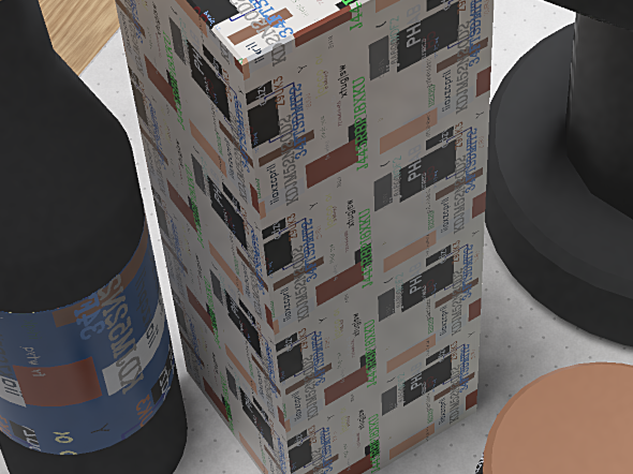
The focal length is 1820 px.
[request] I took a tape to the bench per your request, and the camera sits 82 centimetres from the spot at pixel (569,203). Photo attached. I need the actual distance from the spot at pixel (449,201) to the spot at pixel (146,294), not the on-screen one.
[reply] 12.4 centimetres
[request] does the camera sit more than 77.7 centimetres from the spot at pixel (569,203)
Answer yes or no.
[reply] yes
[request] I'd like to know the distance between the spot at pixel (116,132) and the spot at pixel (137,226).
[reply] 4 centimetres
